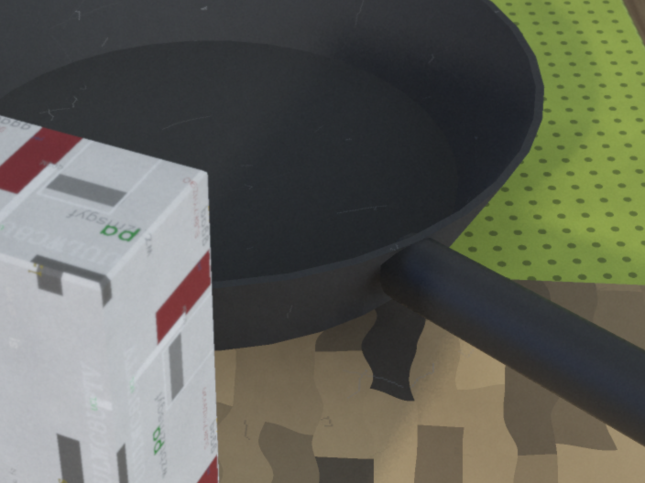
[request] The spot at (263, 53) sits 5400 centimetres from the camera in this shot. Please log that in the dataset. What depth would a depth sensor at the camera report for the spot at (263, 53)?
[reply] That 5400 centimetres doesn't fit this picture. I'd estimate 62 centimetres.
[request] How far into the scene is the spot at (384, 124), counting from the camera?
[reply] 57.9 centimetres, roughly.
